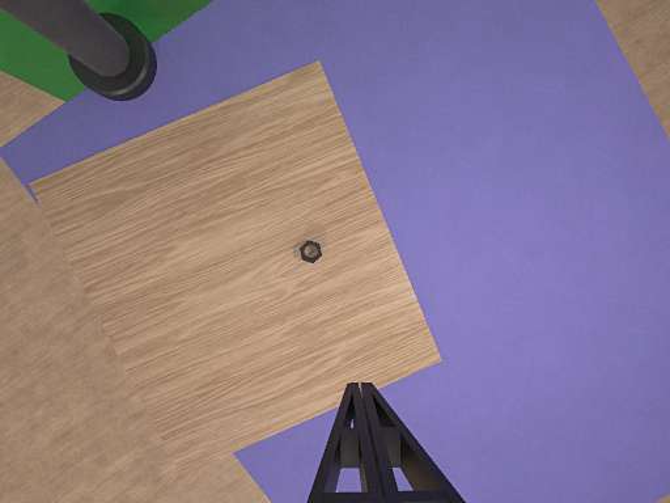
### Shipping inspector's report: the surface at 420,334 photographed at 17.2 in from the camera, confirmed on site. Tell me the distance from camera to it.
17.2 in

